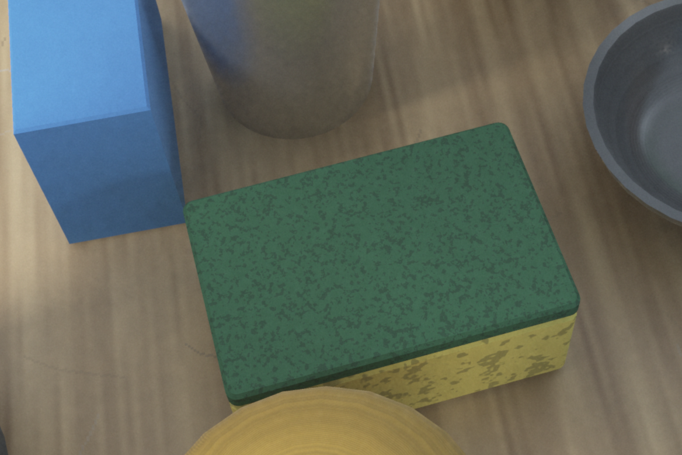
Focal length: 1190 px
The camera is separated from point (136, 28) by 322 mm.
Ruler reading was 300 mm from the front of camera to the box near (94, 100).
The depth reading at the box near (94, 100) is 300 mm.
